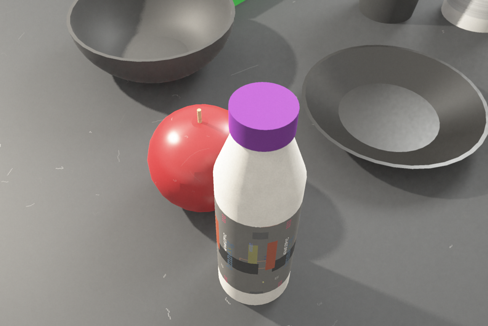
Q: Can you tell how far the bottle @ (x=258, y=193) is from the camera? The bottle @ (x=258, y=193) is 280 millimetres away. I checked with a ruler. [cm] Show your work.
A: Depth ≈ 28.0 cm (as stated)
There's nothing to calculate: the depth is 28.0 cm.
